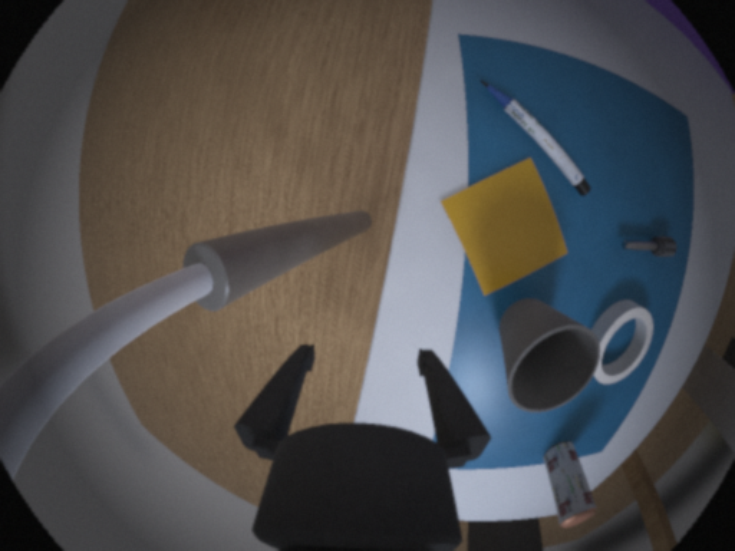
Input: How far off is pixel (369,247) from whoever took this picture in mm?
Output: 1042 millimeters.
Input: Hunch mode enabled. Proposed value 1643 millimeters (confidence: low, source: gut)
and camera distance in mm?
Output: Around 1042 millimeters.
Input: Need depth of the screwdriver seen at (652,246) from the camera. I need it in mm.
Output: Roughly 144 millimeters from the viewpoint.
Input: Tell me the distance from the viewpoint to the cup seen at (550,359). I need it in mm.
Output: Roughly 189 millimeters.
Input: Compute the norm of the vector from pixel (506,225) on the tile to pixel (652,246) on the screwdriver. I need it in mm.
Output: Looks like 186 millimeters.
